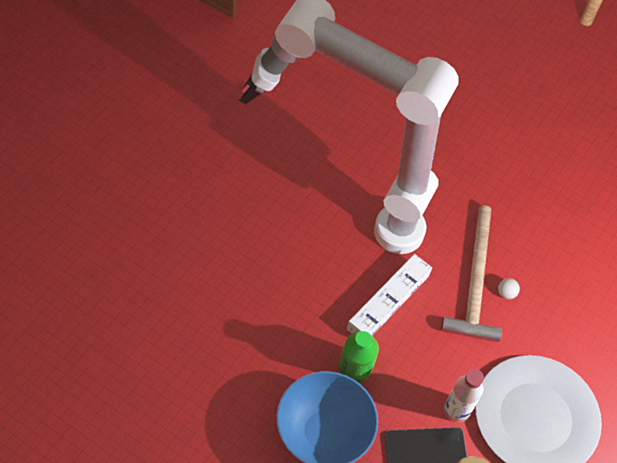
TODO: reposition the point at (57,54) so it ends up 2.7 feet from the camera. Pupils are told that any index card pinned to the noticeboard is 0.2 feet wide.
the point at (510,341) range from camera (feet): 6.6
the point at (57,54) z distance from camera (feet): 7.5
